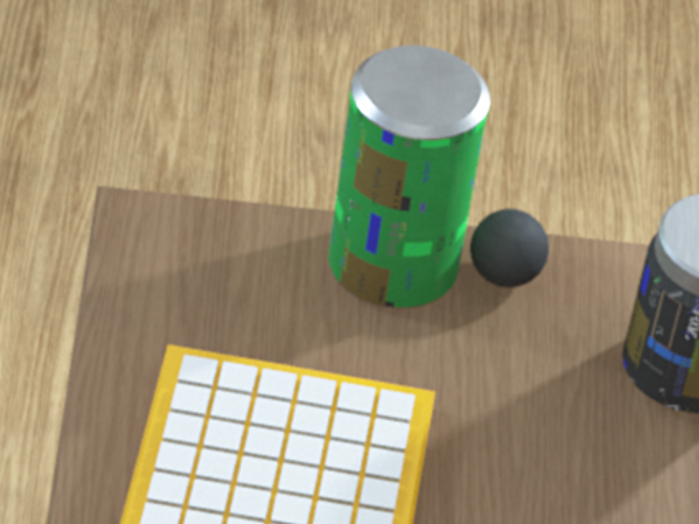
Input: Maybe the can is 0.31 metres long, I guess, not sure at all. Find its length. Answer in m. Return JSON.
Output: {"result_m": 0.13}
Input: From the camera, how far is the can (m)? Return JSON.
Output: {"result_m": 1.37}
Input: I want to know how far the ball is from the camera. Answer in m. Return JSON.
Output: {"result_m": 1.43}
